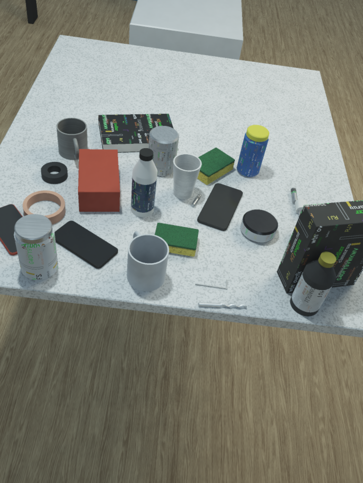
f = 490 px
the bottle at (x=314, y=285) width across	60 mm
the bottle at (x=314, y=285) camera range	939 mm
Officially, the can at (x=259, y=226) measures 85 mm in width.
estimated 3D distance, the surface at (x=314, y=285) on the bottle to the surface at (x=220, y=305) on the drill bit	196 mm
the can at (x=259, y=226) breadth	85 mm
